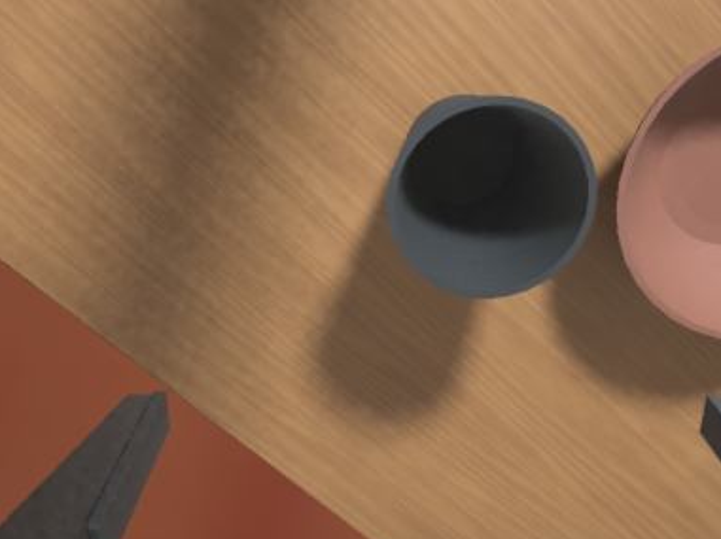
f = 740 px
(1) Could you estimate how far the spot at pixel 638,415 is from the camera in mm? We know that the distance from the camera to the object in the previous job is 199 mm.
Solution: 378 mm
